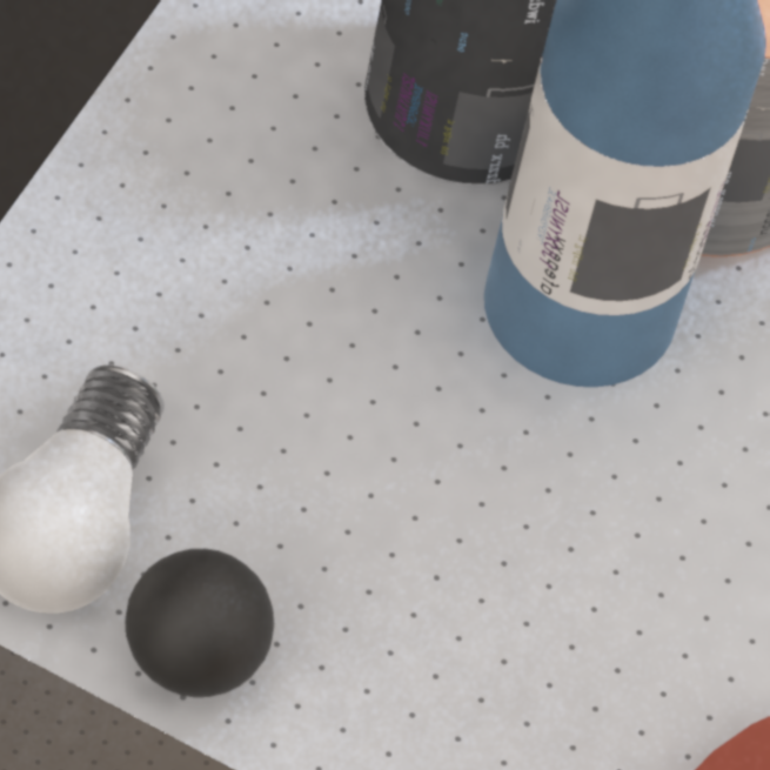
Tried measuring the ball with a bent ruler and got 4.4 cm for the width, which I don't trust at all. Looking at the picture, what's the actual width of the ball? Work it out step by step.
Depth ≈ 115.8 cm
Edges: (125, 622), (274, 622)
Size in the image = 274 − 125 = 149 px
Focal length ≈ 4080 px
Real size = depth × size in the image ÷ focal length = 115.8 × 149 ÷ 4080 = 4.2 cm
